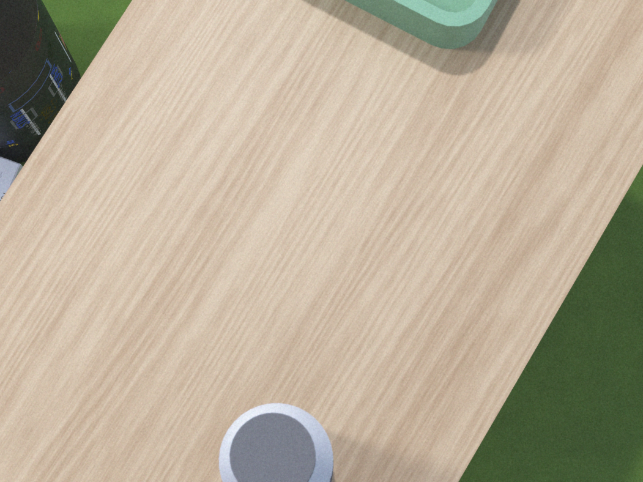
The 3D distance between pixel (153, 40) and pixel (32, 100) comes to 0.202 m.
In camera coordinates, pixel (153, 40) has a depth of 0.708 m.
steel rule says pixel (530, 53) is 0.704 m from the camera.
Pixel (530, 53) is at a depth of 0.704 m.
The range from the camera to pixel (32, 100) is 0.887 m.
